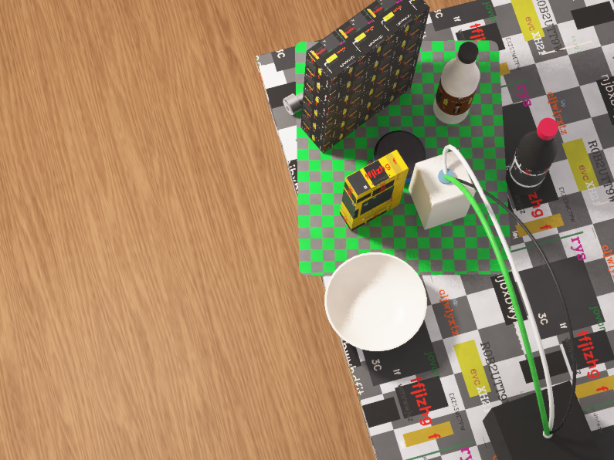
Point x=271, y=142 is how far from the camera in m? 3.6 metres
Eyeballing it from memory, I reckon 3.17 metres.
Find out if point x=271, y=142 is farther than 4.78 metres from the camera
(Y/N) N
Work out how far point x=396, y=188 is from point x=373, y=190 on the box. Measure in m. 0.08 metres
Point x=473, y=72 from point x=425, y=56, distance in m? 0.21 metres
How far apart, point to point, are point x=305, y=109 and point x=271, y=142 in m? 1.05 metres
